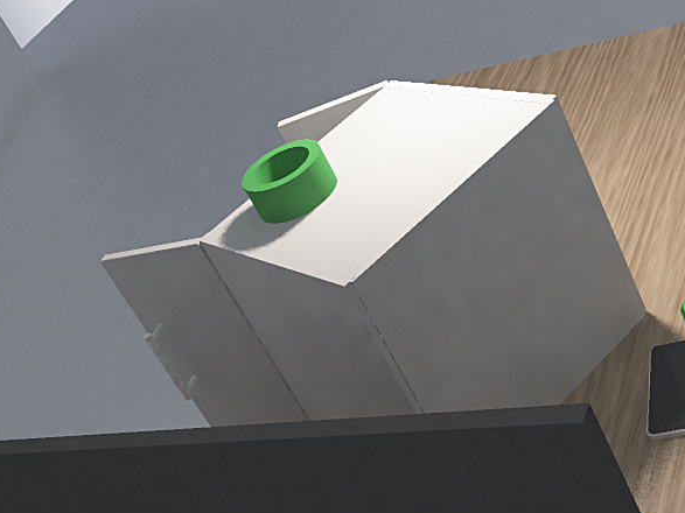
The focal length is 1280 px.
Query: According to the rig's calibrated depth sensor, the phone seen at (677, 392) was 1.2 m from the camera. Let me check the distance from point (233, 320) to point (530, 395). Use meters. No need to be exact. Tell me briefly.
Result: 0.3 m
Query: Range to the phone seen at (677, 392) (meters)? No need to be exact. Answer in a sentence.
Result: You said it's 1.2 m.
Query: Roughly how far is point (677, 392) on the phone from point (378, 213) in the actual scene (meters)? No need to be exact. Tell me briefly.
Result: Straight line: 0.3 m.
